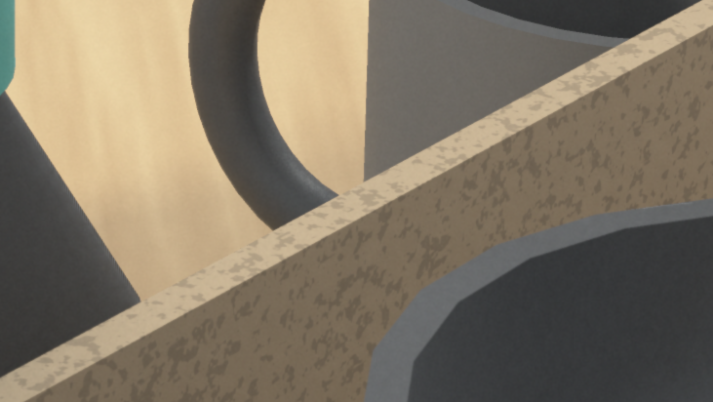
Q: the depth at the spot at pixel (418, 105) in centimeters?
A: Roughly 60.7 cm
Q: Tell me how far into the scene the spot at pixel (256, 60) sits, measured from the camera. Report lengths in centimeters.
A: Roughly 66.9 cm
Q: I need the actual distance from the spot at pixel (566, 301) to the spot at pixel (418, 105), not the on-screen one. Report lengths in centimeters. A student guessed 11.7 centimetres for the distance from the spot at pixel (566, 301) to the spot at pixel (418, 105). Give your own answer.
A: Roughly 24.2 cm
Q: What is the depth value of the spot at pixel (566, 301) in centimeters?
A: Roughly 36.6 cm
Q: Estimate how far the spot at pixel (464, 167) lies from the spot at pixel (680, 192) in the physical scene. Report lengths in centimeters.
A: Roughly 4.3 cm
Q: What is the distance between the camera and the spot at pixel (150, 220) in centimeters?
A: Roughly 71.5 cm
